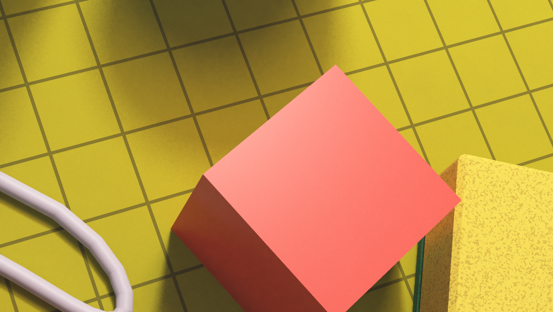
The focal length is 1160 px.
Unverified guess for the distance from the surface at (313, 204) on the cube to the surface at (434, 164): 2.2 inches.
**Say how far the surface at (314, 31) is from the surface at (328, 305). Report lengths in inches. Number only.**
5.1

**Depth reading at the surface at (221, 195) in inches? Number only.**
13.3

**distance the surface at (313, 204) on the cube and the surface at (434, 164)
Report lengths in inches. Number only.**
3.7

